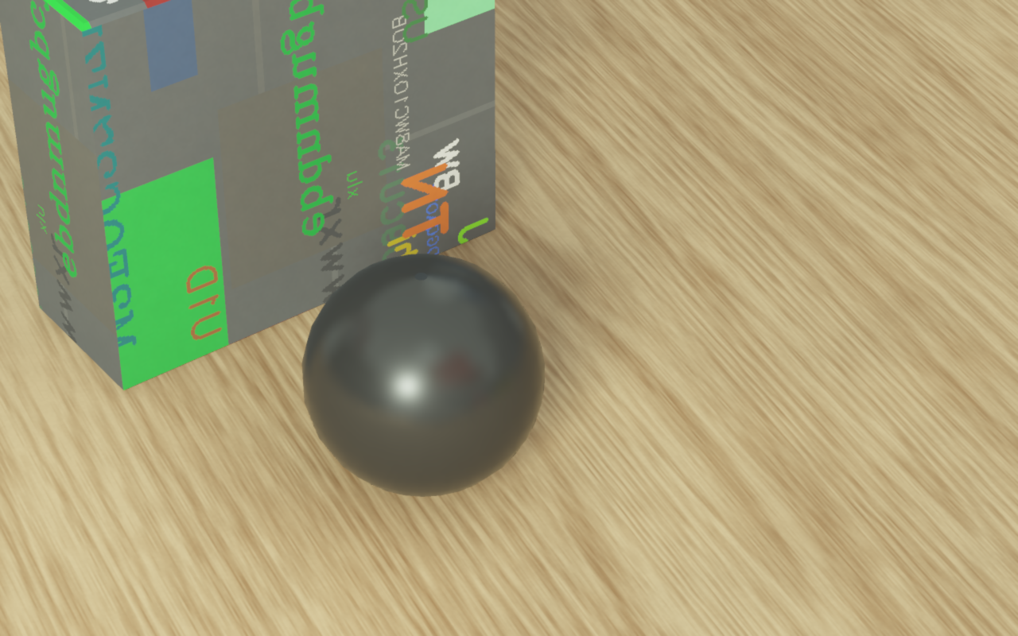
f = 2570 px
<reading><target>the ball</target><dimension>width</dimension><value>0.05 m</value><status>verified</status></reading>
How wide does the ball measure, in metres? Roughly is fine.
0.05 m
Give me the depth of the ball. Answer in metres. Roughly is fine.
0.52 m
